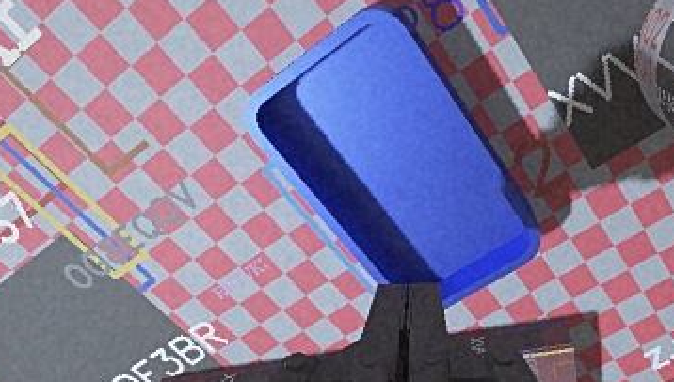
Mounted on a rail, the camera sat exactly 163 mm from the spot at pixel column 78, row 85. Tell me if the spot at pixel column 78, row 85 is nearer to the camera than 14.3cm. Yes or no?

no

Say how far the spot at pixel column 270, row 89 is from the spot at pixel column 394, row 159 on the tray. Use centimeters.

3.5cm

